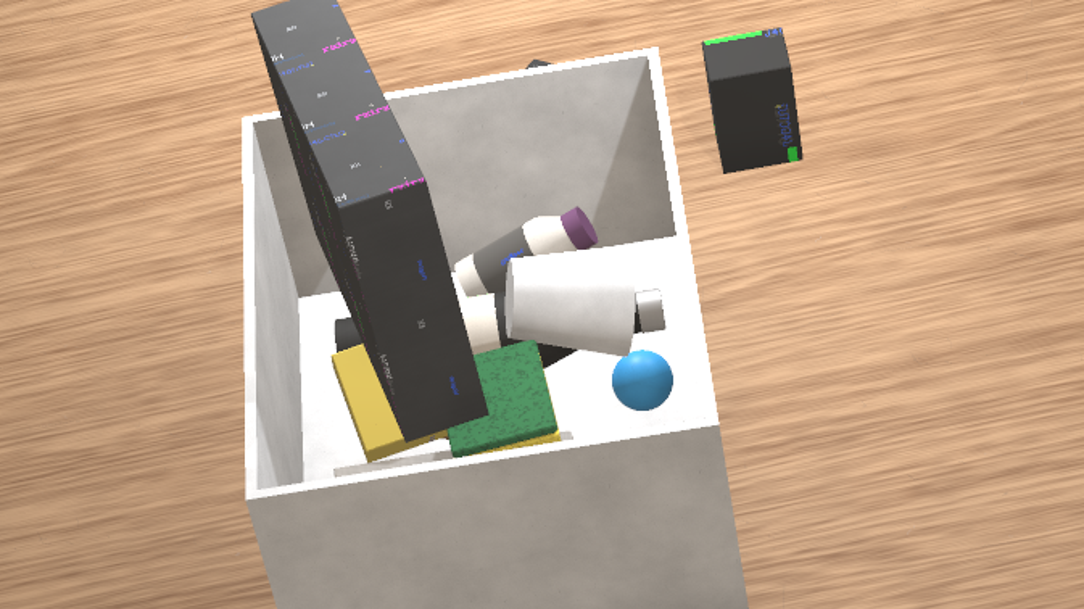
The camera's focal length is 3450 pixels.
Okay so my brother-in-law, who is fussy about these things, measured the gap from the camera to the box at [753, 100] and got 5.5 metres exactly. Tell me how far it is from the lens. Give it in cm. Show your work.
Depth = 550.0 cm (as stated)
So the depth is 550.0 cm.
